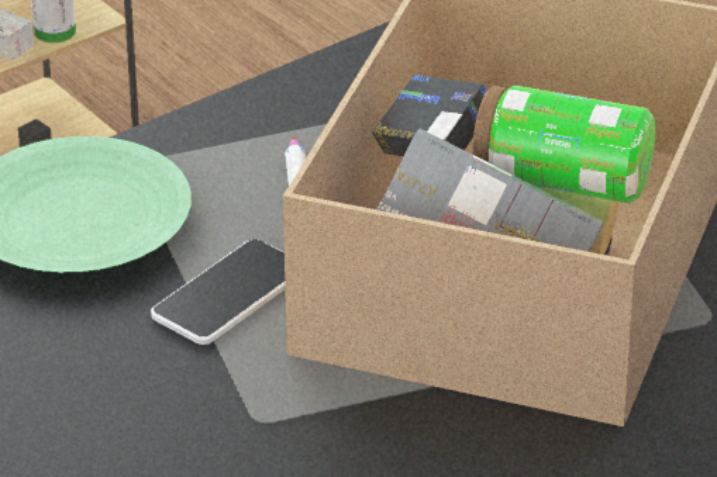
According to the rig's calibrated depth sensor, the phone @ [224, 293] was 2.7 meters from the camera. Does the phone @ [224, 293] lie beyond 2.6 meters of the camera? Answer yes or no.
Yes
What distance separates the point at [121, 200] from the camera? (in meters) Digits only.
2.83
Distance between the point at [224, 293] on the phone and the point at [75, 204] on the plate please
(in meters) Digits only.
0.21
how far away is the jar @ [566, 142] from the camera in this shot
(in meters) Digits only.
2.58
